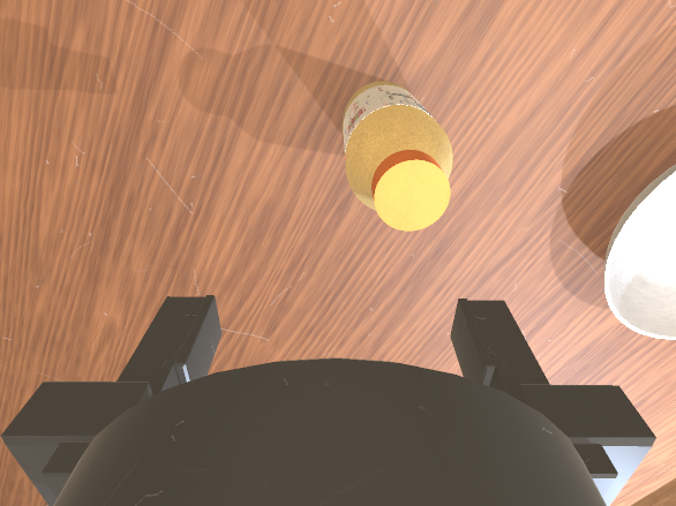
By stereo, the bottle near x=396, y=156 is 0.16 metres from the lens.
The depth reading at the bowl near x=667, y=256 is 0.315 metres.
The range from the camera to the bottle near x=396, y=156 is 0.16 metres.
